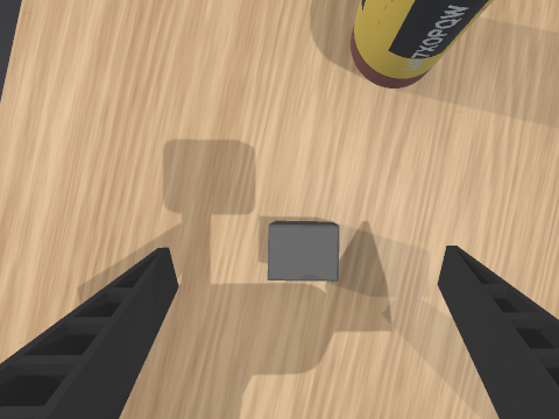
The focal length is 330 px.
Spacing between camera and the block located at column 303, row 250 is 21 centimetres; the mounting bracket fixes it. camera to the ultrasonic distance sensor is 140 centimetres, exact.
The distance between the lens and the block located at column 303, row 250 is 21 centimetres.
